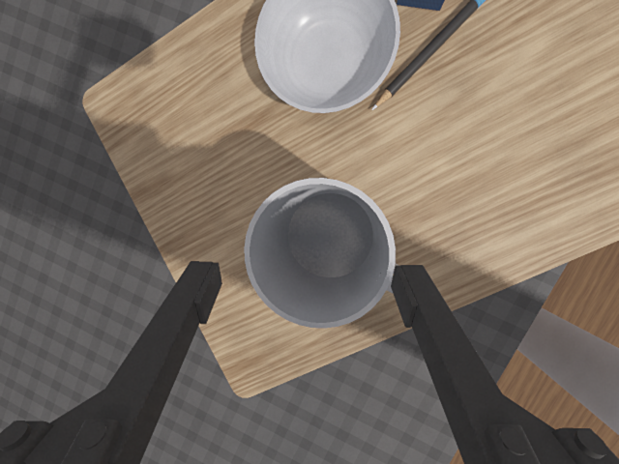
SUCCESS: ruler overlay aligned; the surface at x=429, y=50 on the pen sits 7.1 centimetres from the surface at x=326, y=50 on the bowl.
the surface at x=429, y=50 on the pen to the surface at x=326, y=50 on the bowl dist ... 7.1 centimetres
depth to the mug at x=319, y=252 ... 22 centimetres
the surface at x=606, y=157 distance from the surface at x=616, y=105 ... 3.3 centimetres
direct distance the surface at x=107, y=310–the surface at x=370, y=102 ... 28.2 centimetres
